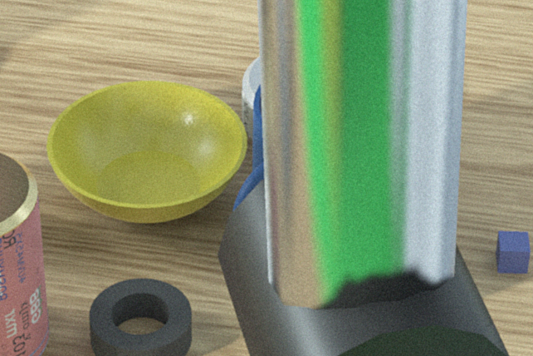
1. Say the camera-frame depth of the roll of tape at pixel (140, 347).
997 mm
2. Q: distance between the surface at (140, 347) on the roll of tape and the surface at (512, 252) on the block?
222 mm
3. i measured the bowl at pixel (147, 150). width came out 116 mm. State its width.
116 mm
